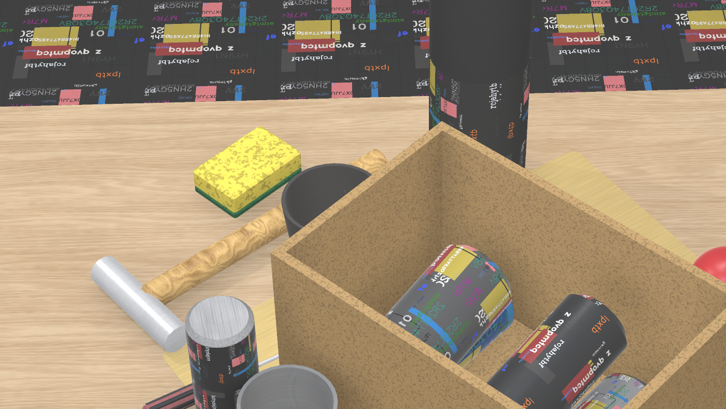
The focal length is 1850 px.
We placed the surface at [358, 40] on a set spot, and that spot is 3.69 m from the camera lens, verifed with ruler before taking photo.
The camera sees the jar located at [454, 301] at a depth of 1.62 m.
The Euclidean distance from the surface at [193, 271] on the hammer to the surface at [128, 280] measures 0.06 m.
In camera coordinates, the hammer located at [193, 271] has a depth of 1.83 m.
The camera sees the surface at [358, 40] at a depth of 3.69 m.
